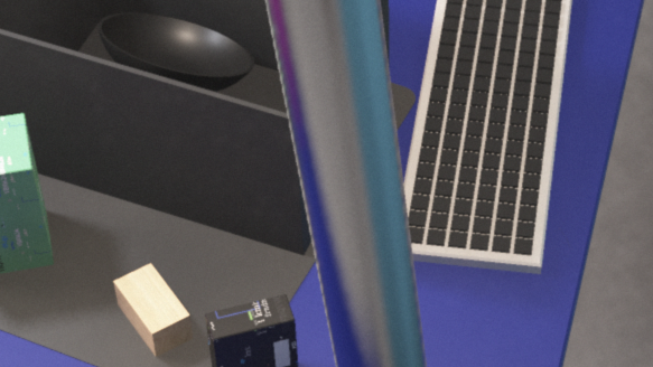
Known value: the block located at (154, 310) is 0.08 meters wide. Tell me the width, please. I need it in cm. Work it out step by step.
True size = 8.0 cm (as stated)
So the width is 8.0 cm.
